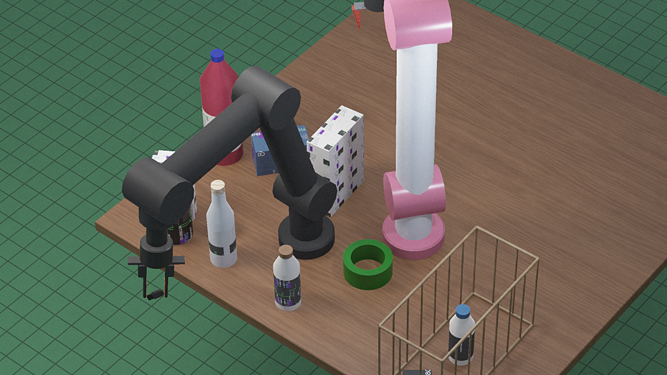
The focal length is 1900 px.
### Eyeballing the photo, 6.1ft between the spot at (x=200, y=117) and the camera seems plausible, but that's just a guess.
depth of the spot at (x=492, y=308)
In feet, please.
12.7ft.

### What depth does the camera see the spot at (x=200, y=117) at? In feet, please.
18.1ft.

